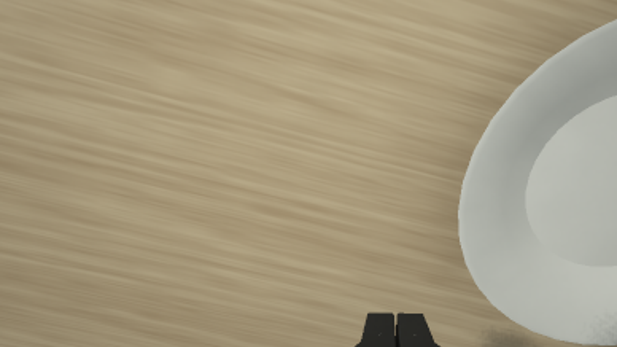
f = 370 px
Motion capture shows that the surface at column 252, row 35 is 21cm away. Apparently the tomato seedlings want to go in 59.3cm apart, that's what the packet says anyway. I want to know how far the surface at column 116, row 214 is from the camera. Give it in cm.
27.6 centimetres
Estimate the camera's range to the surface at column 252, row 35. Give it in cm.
21 centimetres
